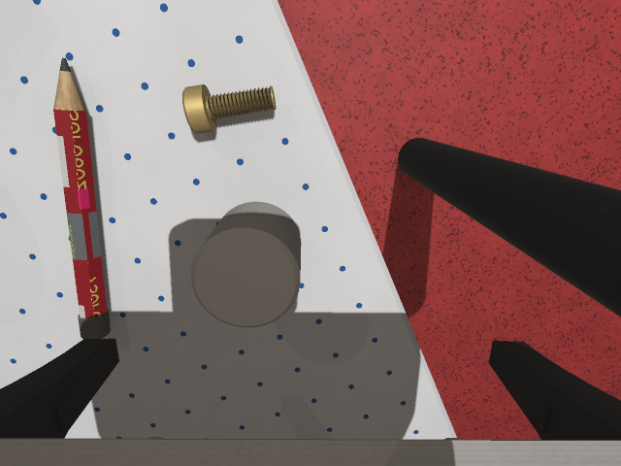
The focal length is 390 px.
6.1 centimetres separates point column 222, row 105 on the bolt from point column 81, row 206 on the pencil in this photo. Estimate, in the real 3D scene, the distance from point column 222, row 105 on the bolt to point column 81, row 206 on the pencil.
6.1 centimetres

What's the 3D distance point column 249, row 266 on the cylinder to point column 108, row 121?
I get 7.4 centimetres.

